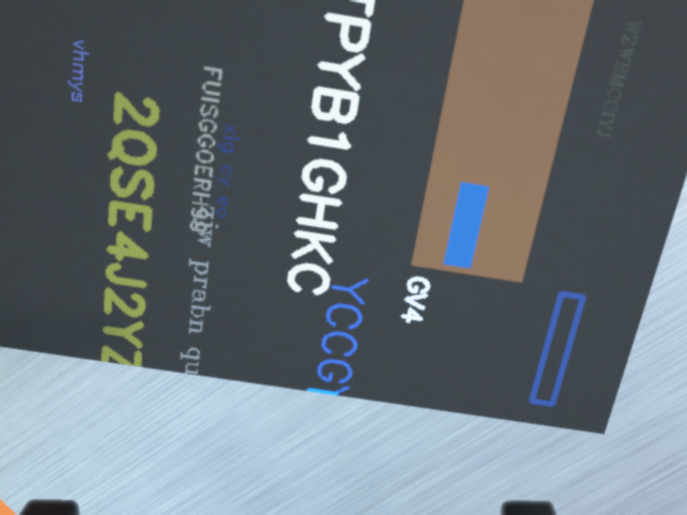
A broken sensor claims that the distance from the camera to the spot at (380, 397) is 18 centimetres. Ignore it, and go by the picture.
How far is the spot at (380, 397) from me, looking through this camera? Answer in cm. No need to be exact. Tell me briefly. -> Seen from the camera, the spot at (380, 397) lies at a depth of 21 centimetres.
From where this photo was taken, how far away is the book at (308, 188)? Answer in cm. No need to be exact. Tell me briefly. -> The book at (308, 188) is at a depth of 19 centimetres.
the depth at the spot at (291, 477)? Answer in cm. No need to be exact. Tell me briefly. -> The camera sees the spot at (291, 477) at a depth of 23 centimetres.
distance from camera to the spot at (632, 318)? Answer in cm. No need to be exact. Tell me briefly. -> The camera sees the spot at (632, 318) at a depth of 20 centimetres.
